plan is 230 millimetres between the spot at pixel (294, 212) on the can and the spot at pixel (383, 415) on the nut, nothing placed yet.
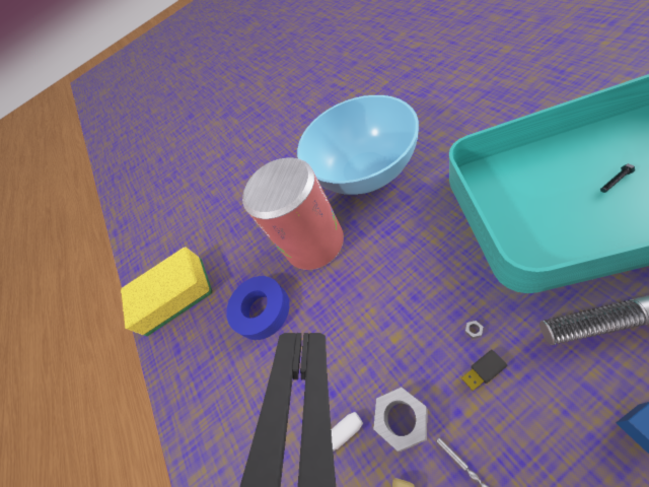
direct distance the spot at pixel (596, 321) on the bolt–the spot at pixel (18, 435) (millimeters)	1740
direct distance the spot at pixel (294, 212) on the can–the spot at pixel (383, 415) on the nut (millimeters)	182
